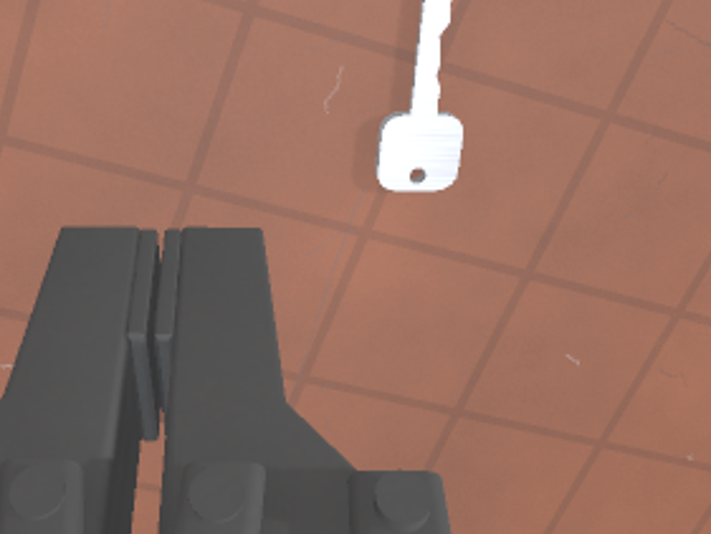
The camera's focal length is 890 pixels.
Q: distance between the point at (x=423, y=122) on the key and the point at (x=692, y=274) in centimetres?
Roughly 8.8 cm
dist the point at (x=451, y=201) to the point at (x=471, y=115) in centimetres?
Roughly 2.2 cm
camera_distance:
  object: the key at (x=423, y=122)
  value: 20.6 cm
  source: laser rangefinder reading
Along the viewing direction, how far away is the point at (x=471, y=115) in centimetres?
Roughly 21.1 cm
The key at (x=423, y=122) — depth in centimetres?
20.6 cm
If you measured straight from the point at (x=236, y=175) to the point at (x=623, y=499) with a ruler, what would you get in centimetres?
Roughly 15.6 cm
